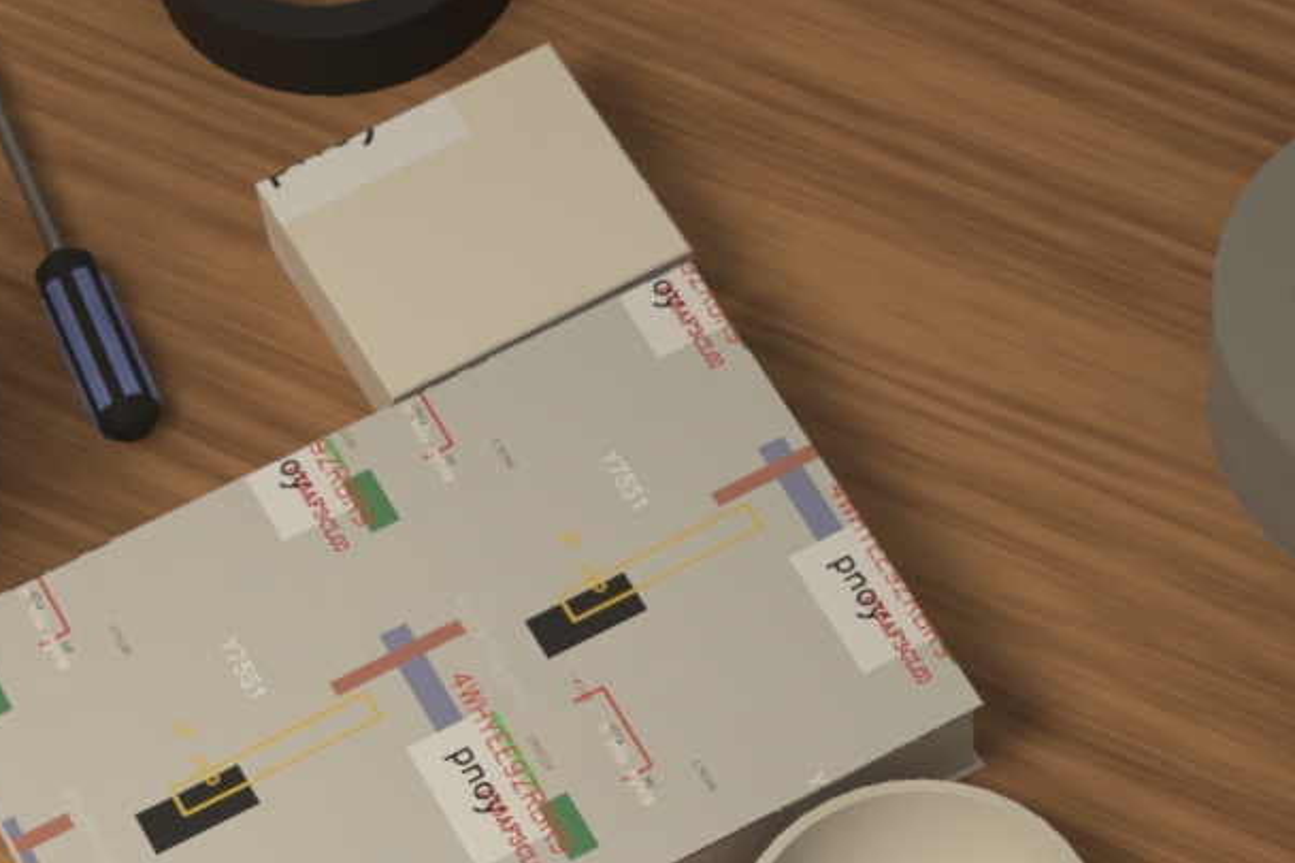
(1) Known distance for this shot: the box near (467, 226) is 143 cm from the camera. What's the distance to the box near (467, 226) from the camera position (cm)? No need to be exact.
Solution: 143 cm
